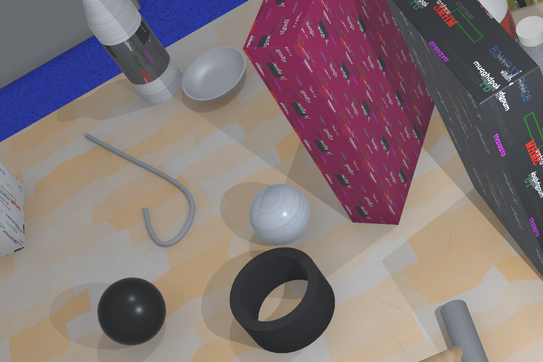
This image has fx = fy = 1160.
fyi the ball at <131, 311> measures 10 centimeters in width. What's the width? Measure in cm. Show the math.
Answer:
Actual size ≈ 10.0 cm (as stated)
Answer: 10.0 cm
